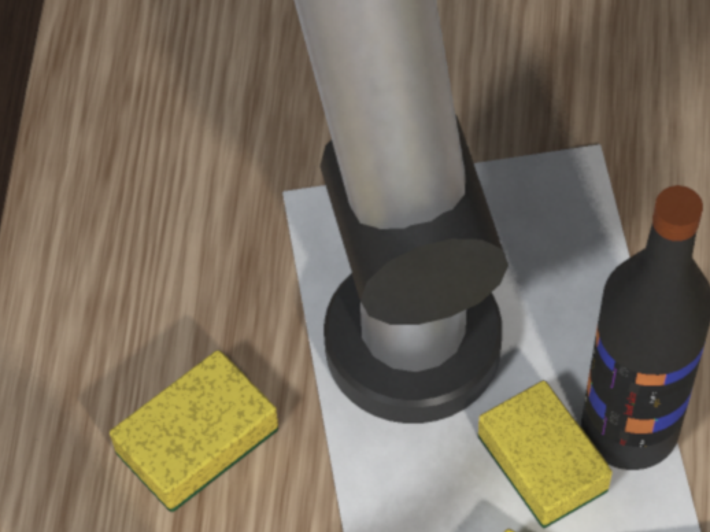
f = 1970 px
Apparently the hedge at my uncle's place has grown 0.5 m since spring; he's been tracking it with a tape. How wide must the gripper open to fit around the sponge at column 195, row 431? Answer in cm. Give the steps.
Distance ≈ 147.4 cm
Edges: (164, 390), (227, 471)
Size in pixels = √((227 - 164)² + (471 - 390)²) = 103 px
Real size = distance × size in pixels / focal length = 147.4 × 103 / 1970 = 7.7 cm
